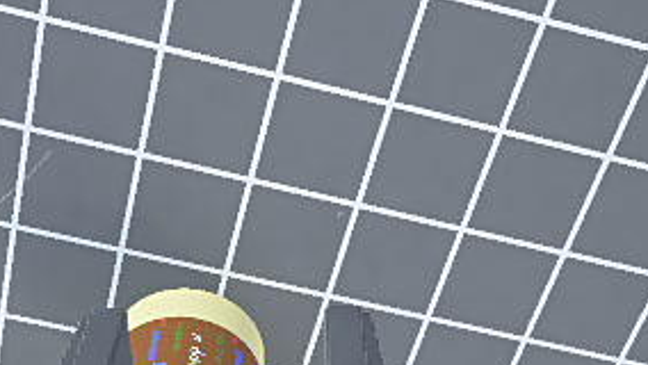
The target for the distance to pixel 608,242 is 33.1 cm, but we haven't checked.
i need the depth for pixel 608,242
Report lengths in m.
0.275 m.
